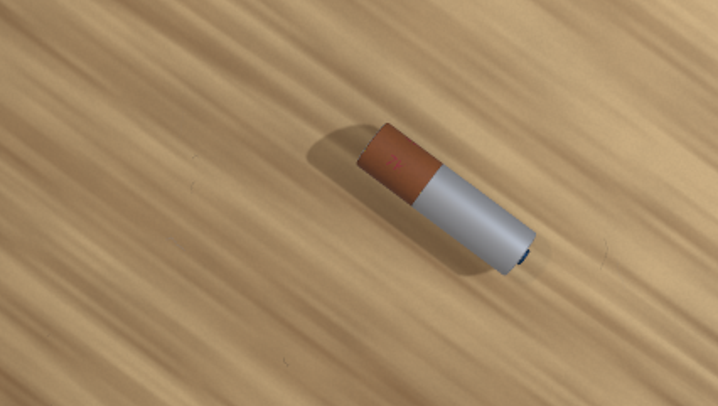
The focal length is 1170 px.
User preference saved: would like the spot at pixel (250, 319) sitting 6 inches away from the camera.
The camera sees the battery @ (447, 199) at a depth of 12 inches.
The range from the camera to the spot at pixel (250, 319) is 13 inches.
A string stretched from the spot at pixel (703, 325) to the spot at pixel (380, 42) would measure 5 inches.
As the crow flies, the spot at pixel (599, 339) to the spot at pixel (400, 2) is 4 inches.
